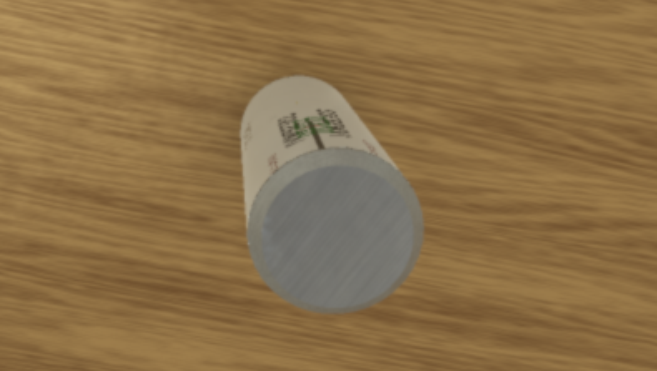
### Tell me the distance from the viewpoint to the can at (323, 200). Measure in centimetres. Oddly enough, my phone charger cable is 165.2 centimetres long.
22.1

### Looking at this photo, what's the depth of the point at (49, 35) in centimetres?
32.2

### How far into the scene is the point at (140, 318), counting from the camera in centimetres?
37.1

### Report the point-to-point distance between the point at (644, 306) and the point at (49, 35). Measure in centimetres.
31.9

